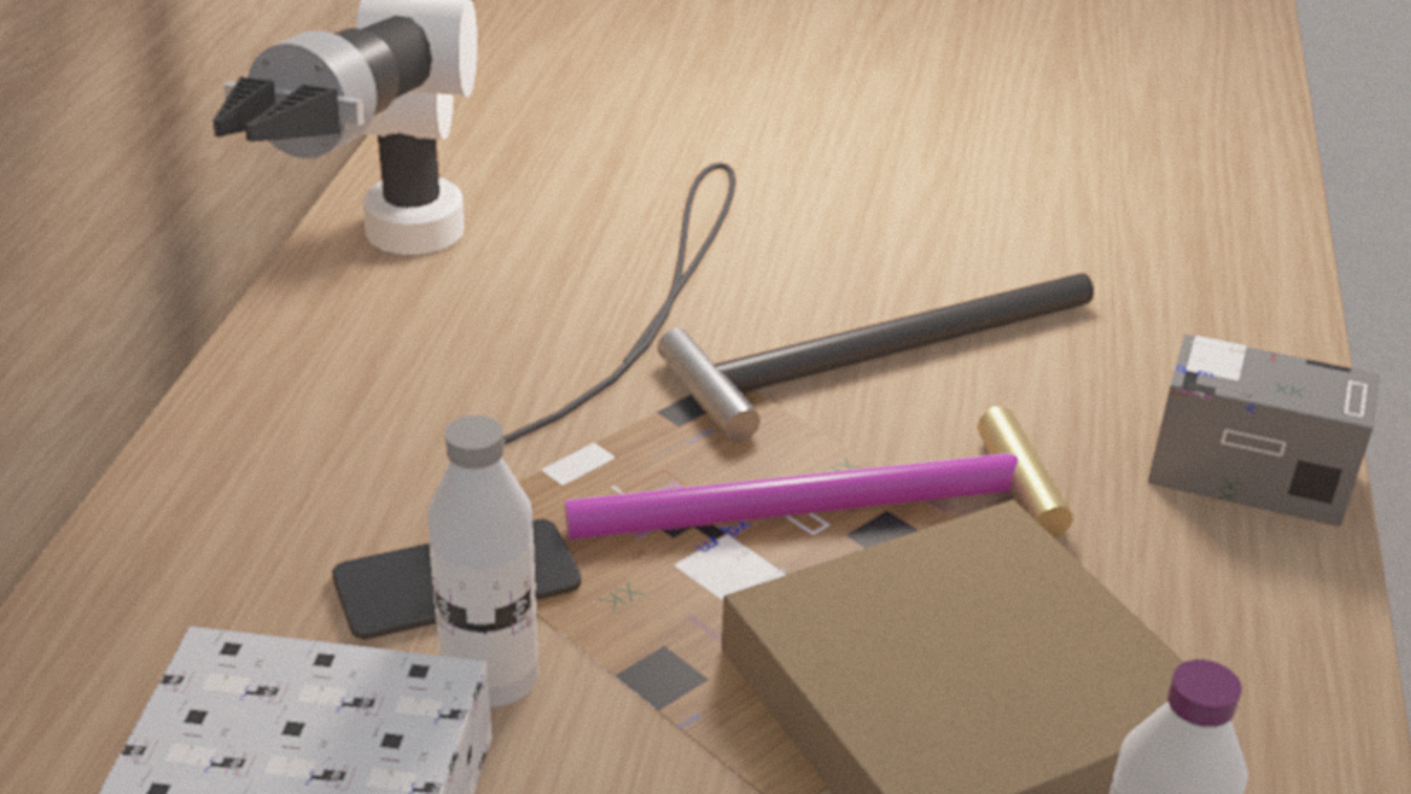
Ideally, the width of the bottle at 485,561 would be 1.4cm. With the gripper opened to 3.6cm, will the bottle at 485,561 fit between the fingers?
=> Nope
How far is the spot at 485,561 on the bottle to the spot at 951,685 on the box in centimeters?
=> About 26cm
